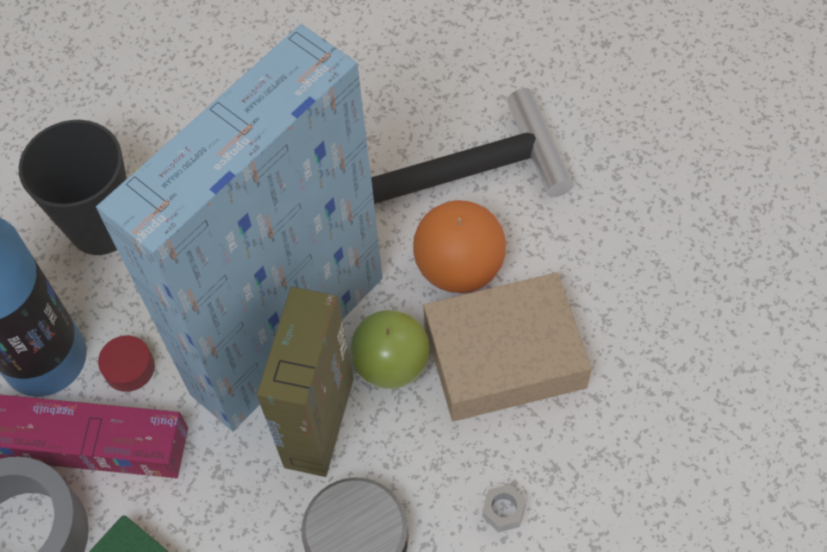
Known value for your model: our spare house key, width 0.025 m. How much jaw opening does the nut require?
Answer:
approx. 0.032 m
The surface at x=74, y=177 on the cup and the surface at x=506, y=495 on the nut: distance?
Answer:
approx. 0.489 m
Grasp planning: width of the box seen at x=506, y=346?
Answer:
approx. 0.124 m
